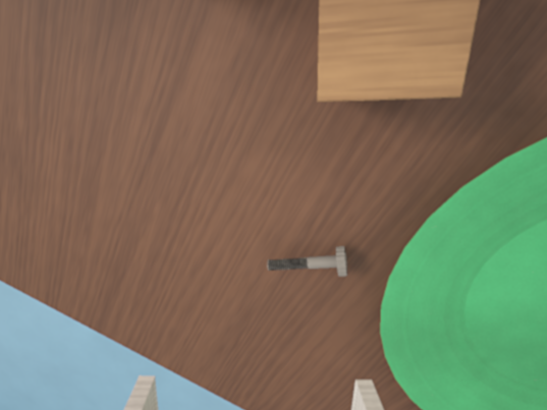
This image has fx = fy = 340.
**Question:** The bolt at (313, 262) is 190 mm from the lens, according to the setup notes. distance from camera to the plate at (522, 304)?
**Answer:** About 185 mm

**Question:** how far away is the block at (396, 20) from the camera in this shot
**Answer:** About 109 mm

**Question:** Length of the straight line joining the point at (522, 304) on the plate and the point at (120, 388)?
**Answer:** About 315 mm

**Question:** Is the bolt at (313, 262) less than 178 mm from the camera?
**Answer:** No

